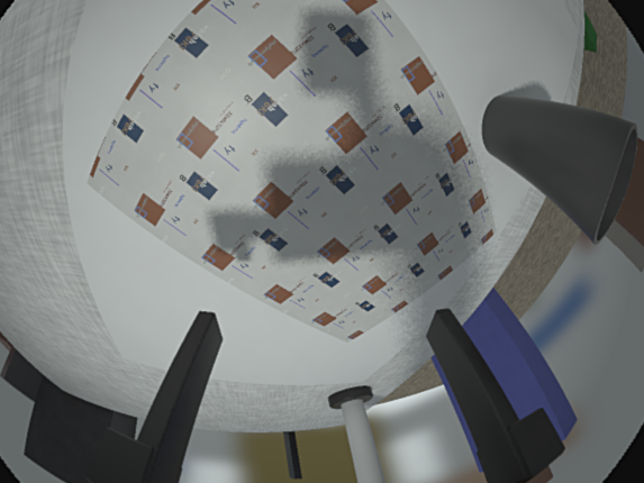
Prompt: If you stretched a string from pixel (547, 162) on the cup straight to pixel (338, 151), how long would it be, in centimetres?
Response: Roughly 12.6 cm.

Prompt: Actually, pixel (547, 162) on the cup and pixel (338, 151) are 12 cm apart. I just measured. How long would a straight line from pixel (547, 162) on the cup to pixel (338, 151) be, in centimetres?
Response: 12 cm.

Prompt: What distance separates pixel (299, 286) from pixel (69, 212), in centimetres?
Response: Roughly 19.5 cm.

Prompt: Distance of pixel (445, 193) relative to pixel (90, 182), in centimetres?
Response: Roughly 24.7 cm.

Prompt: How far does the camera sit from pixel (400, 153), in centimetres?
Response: Roughly 13.2 cm.

